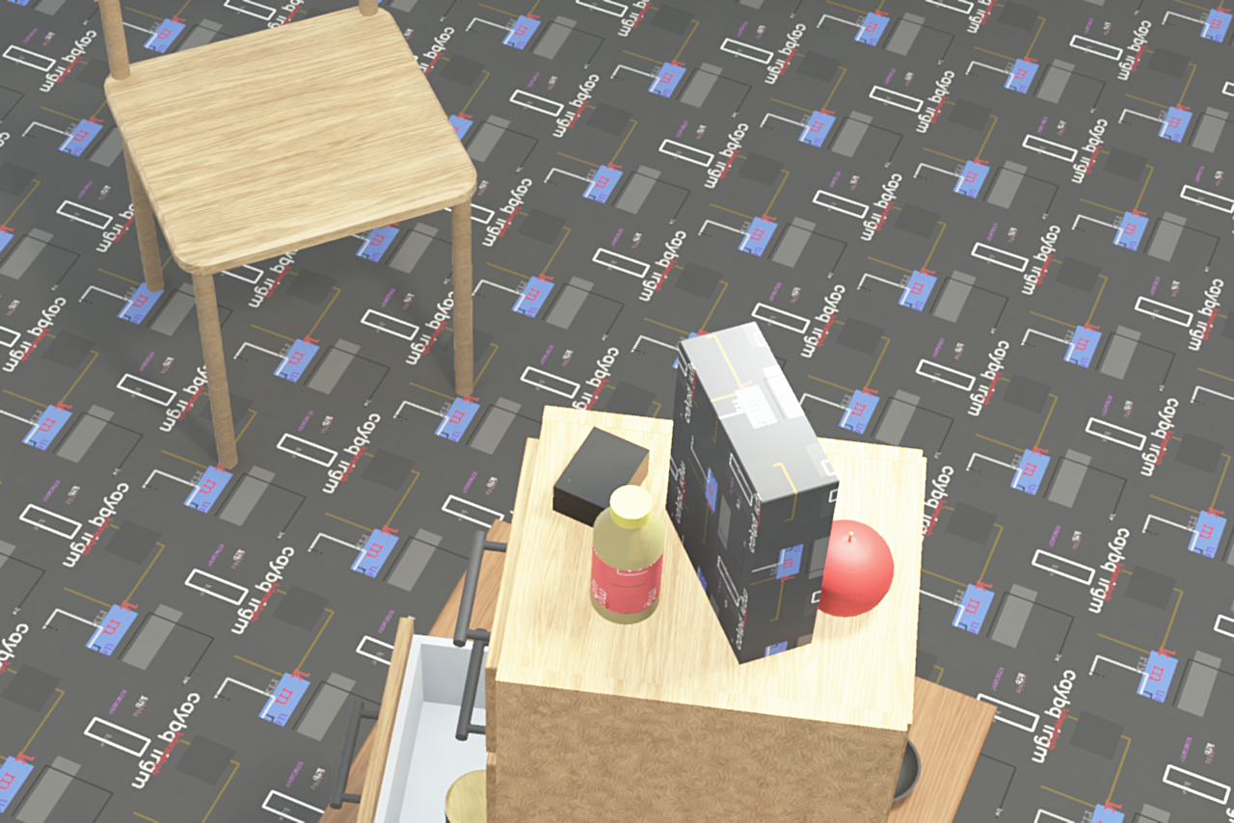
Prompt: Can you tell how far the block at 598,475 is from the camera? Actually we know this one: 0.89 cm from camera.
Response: That 0.89 cm doesn't fit this picture. I'd estimate 193 cm.

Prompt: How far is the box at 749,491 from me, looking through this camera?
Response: 172 cm

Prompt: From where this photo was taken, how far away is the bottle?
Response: 181 cm

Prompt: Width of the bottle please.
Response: 5 cm

